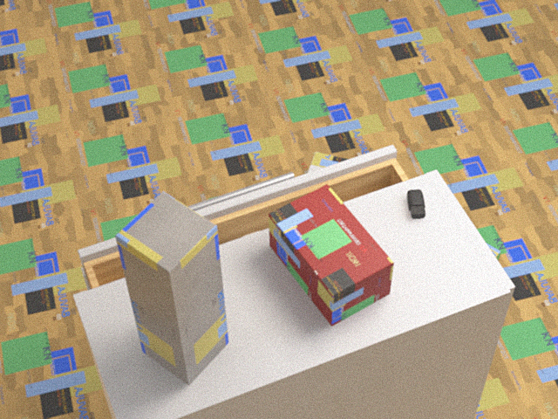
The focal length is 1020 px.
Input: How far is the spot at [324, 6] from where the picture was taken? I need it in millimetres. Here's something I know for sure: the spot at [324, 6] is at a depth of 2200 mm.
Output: 2200 mm
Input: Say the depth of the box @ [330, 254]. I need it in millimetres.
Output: 1137 mm
